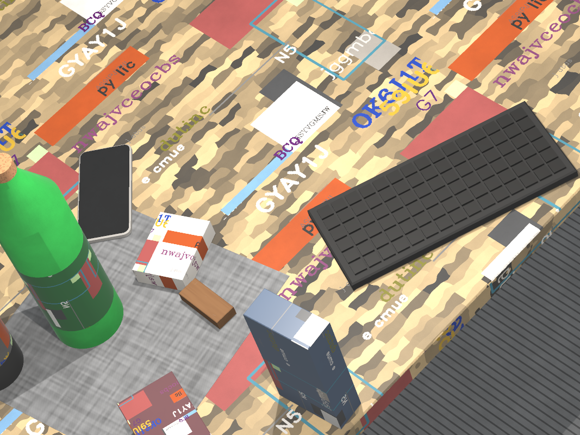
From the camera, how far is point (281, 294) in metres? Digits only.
2.1
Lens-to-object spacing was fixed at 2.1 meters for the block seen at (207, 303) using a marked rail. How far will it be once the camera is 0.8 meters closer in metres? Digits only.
1.3
